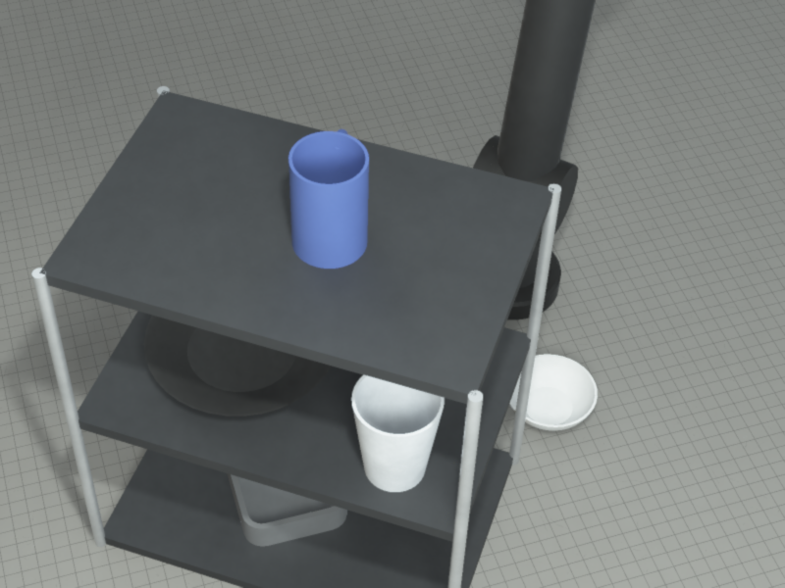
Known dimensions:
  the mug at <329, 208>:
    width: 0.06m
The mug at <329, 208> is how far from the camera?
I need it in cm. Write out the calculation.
Real size ≈ 6.0 cm, as given
Edges: (290, 198), (367, 198)
Size in pixels = 367 - 290 = 77 px
Focal length ≈ 1480 px
Distance = focal length × real size / size in pixels = 1480 × 6.0 / 77 = 115.3 cm
